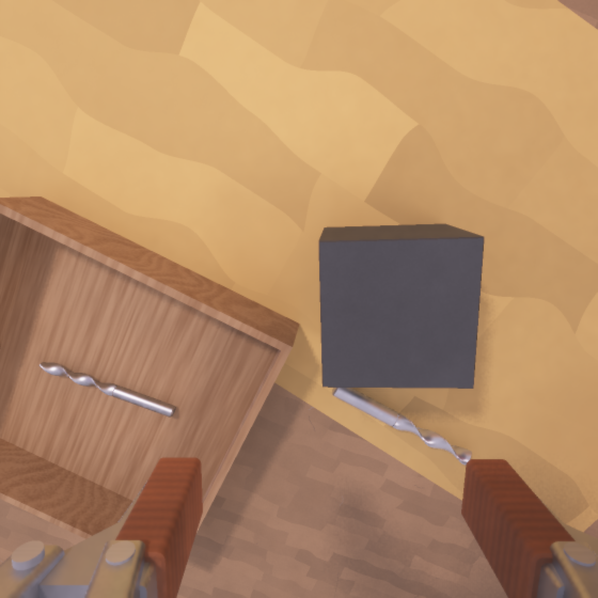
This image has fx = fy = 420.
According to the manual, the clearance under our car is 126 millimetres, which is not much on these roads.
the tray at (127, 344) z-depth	225 millimetres
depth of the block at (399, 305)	151 millimetres
